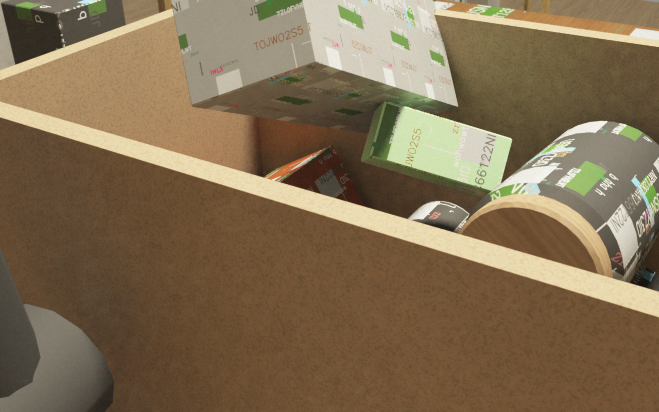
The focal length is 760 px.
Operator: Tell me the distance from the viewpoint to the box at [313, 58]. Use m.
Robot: 0.314 m
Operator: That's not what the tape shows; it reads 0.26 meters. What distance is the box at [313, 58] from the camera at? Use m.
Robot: 0.26 m
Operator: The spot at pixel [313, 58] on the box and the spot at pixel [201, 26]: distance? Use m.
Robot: 0.049 m
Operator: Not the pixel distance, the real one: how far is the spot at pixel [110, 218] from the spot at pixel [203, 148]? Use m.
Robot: 0.182 m
